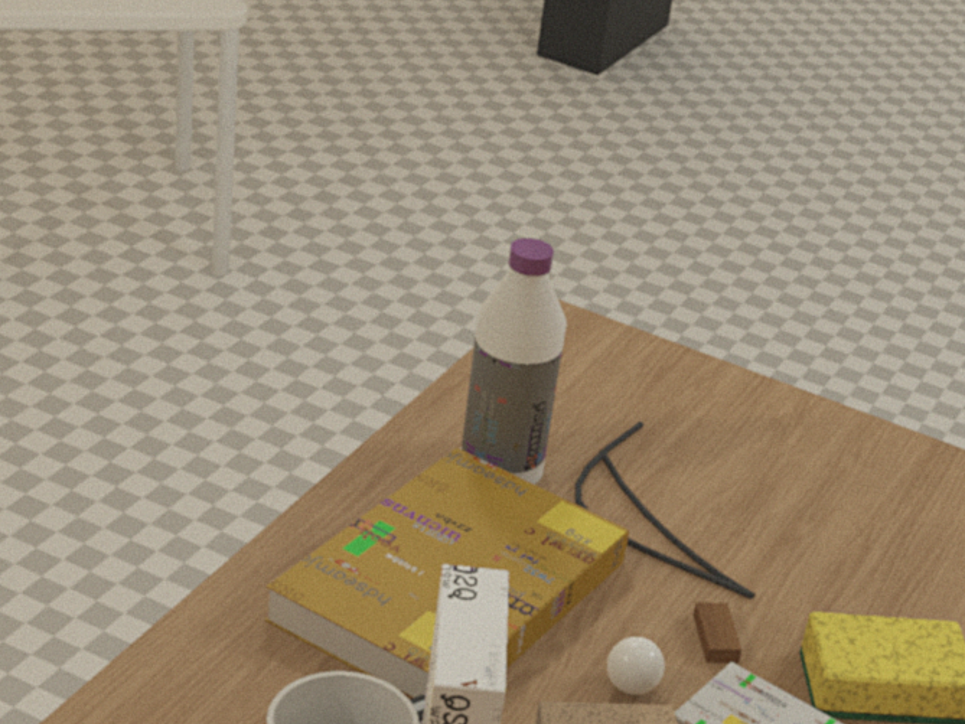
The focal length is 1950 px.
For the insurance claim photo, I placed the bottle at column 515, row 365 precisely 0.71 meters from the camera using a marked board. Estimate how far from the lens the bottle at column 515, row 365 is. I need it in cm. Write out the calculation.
Distance from the camera = 71.0 cm (your figure)
No estimate is needed, so the answer is 71.0 cm.
